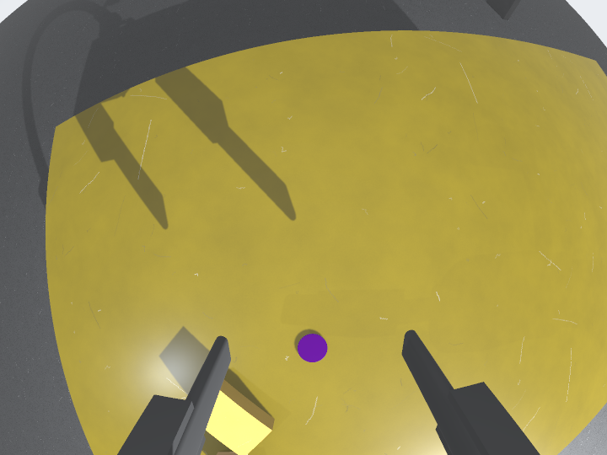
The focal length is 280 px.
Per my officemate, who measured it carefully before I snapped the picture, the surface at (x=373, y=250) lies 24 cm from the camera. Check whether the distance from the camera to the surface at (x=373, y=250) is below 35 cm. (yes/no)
yes

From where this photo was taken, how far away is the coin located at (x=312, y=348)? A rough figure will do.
The depth is 22 cm.

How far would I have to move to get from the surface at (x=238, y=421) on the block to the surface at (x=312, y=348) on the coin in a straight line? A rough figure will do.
It comes to 9 cm.

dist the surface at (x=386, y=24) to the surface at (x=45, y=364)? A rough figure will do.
I get 240 cm.

